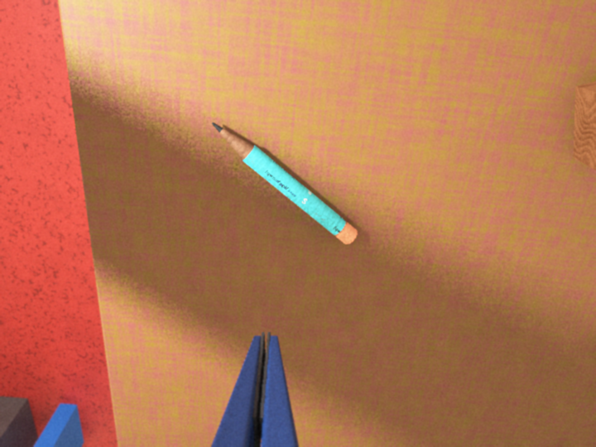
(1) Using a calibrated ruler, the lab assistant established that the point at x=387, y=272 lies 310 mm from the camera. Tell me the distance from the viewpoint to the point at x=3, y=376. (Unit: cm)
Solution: 127
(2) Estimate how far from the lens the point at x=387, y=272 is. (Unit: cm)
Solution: 31
